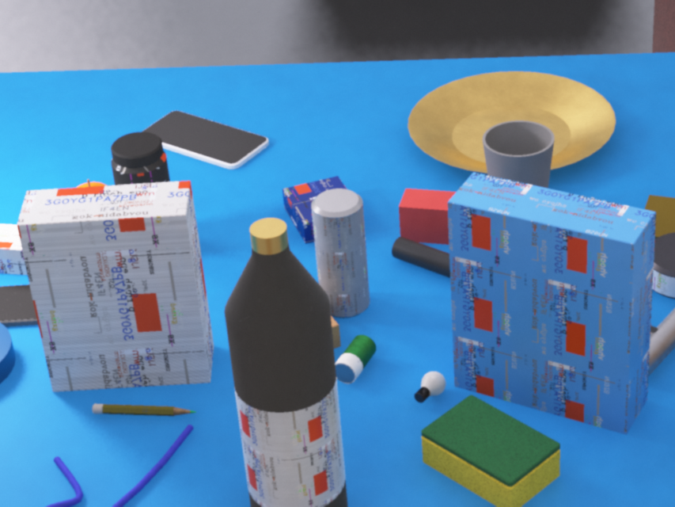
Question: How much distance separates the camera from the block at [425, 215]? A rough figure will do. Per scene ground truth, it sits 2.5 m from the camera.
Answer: 2.5 m

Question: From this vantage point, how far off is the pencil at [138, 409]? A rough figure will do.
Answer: 2.2 m

